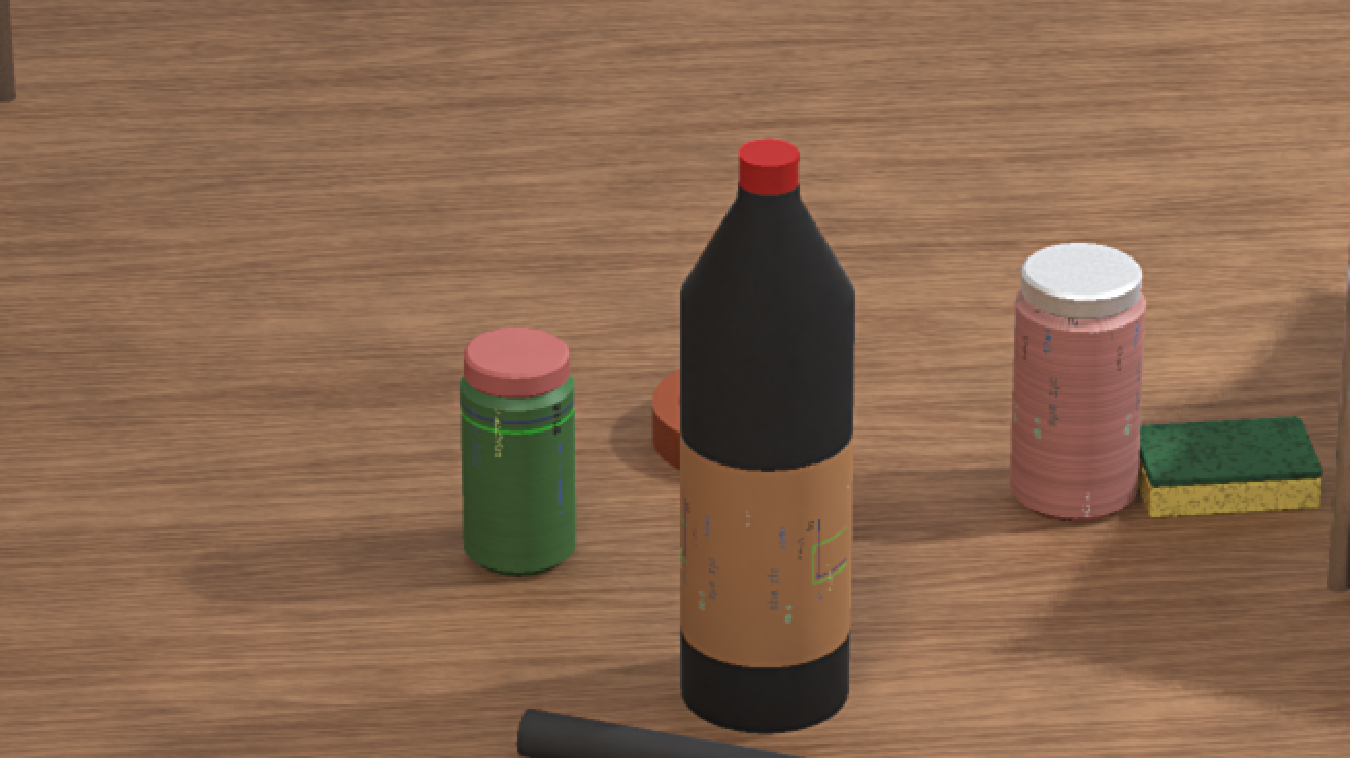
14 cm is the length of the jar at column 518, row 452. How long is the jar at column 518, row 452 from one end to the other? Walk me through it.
Real size ≈ 14.0 cm (given)
No estimate is needed, so the answer is 14.0 cm.
